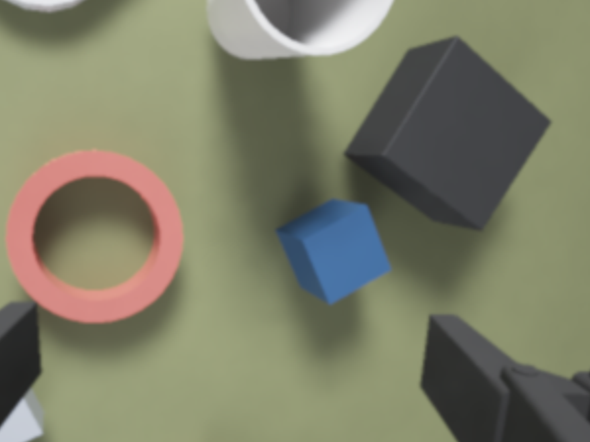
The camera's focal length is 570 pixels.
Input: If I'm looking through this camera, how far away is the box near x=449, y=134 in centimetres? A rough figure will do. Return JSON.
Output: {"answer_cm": 38}
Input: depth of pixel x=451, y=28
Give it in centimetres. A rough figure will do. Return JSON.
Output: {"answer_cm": 43}
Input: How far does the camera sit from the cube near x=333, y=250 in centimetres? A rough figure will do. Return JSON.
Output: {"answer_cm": 36}
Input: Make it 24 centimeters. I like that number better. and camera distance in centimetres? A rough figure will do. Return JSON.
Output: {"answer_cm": 36}
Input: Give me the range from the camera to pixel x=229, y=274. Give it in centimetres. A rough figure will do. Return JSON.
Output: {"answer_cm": 39}
